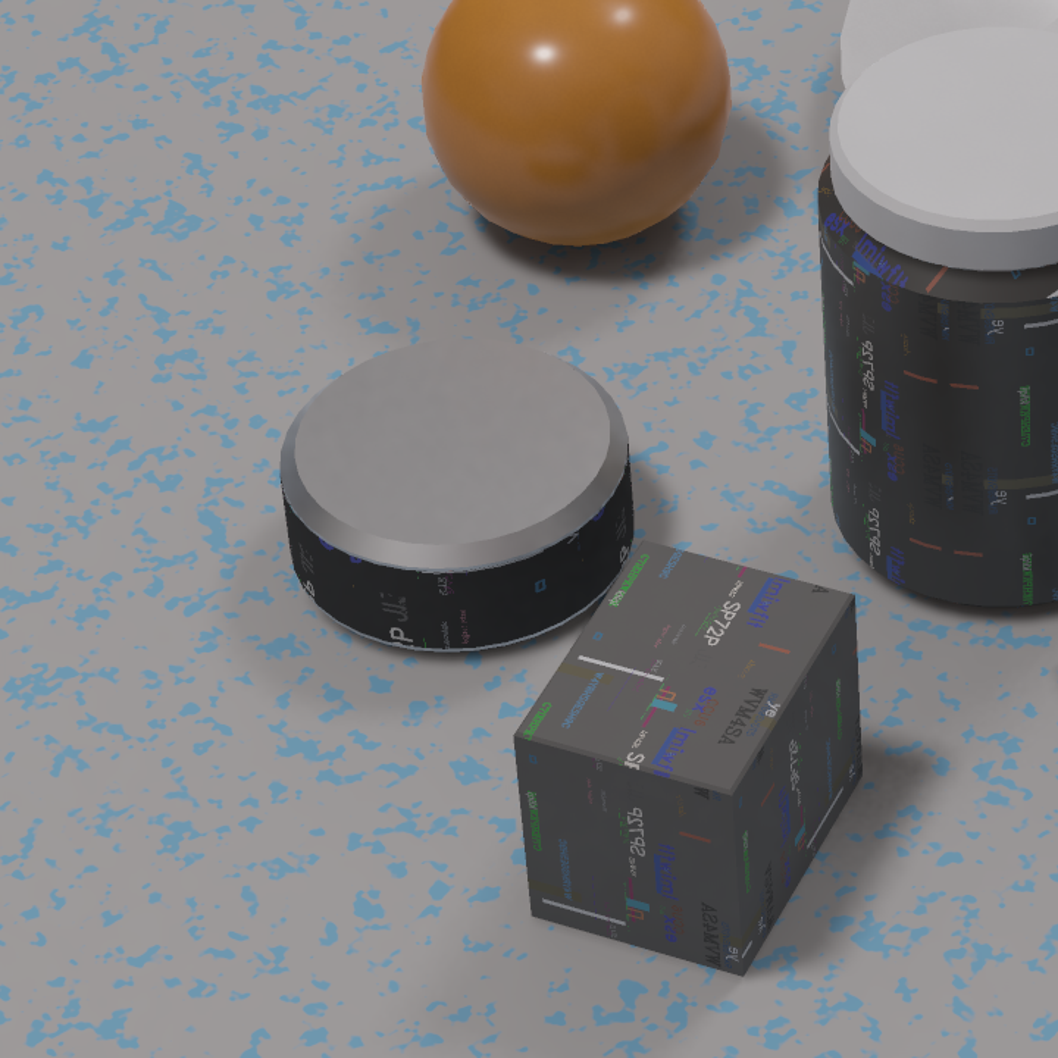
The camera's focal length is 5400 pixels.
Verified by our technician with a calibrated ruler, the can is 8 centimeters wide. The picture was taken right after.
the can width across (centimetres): 8
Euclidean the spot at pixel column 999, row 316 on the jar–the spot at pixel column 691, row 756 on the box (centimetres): 13
